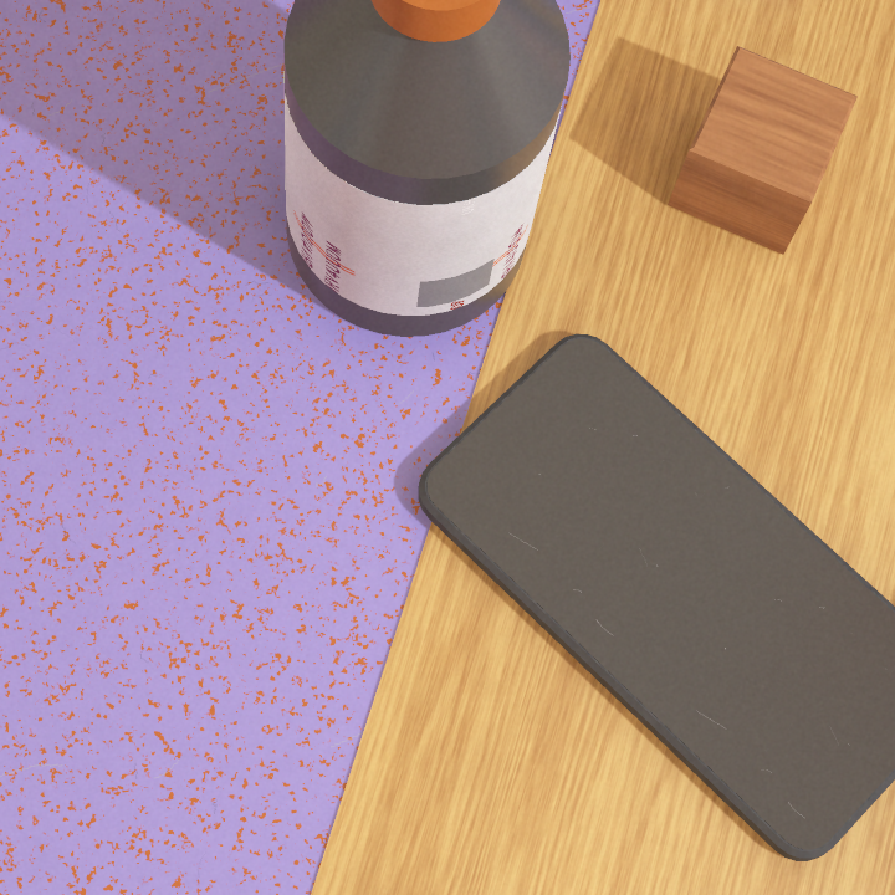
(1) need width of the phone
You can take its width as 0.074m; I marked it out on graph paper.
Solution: 0.074m
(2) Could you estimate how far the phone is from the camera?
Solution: about 0.57m
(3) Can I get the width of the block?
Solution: about 0.038m
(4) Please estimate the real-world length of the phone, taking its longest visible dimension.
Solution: about 0.152m
